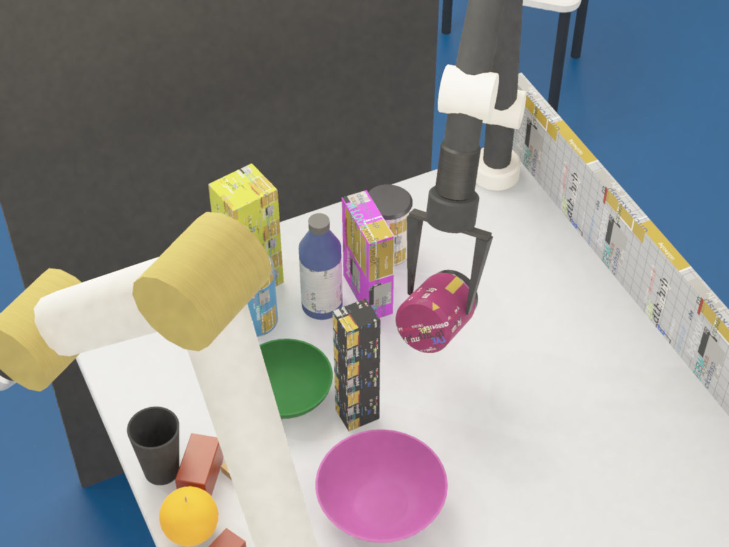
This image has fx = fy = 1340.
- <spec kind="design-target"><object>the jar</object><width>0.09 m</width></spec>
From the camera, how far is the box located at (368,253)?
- 1.86 m
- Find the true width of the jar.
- 0.08 m
